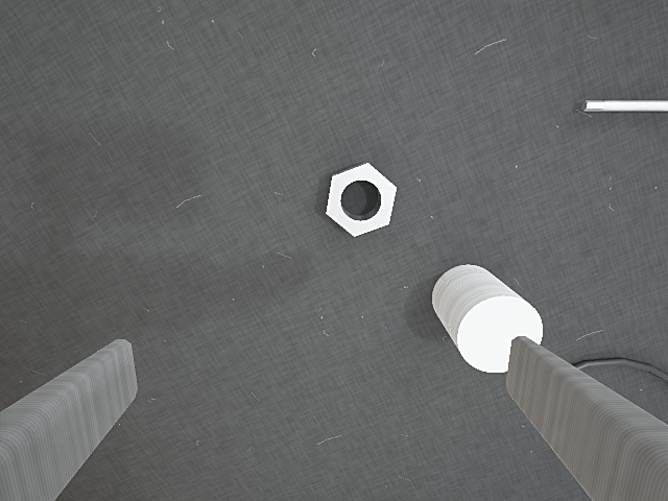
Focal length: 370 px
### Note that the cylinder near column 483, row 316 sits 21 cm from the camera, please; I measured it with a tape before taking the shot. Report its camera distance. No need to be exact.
21 cm

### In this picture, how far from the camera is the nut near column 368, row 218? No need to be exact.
24 cm

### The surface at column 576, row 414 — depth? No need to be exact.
7 cm

